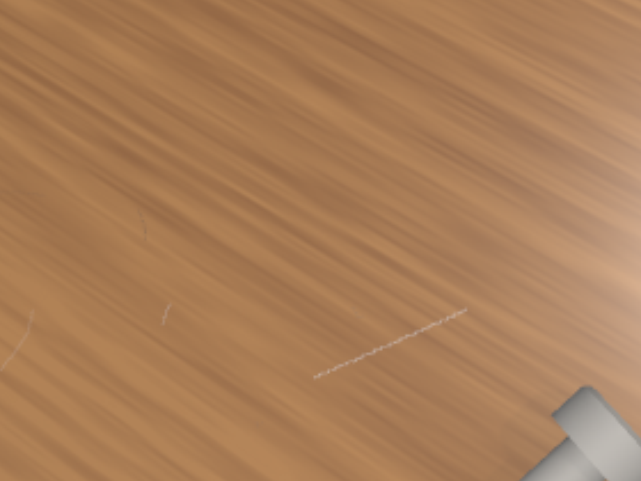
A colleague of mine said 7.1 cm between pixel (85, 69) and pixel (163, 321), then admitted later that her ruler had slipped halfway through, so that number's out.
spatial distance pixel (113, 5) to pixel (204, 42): 3 cm
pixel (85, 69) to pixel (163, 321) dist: 7.3 cm
